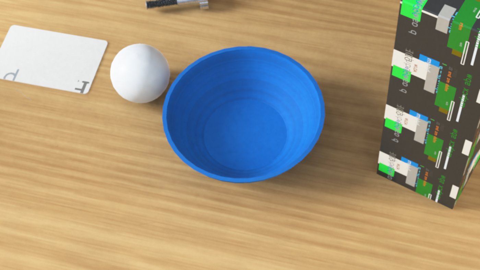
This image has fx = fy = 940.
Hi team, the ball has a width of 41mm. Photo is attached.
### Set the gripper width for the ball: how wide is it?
41mm

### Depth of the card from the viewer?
Approximately 699mm

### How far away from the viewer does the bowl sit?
Approximately 660mm

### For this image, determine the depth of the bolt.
Approximately 710mm

